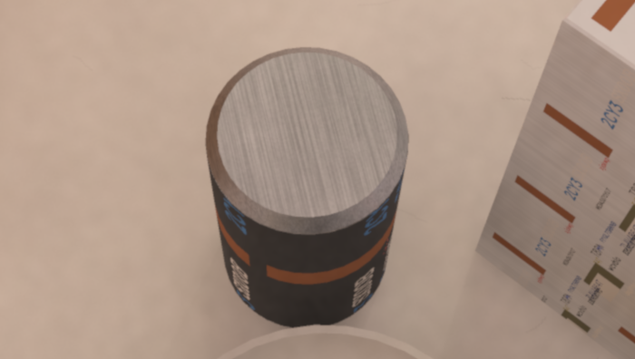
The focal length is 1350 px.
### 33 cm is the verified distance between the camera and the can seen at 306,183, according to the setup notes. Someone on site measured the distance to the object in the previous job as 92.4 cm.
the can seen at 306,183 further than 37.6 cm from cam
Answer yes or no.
No

